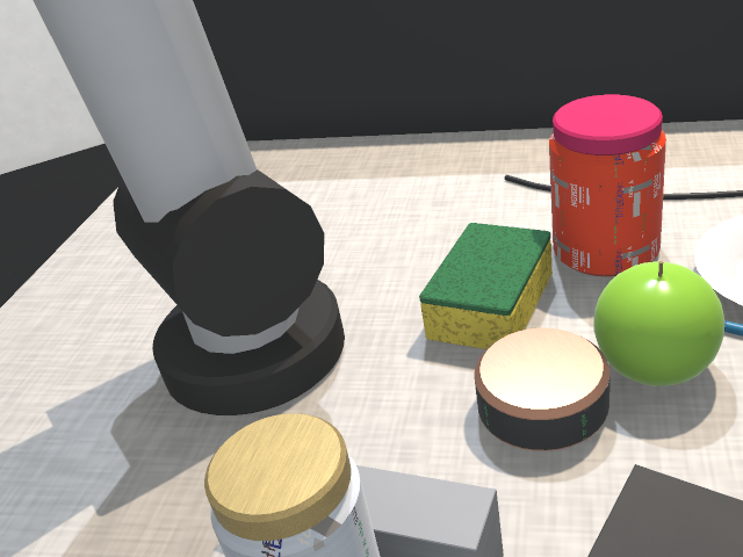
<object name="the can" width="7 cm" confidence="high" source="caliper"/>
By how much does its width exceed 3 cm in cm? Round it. 4 cm
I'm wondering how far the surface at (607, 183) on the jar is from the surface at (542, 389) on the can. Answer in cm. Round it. around 15 cm
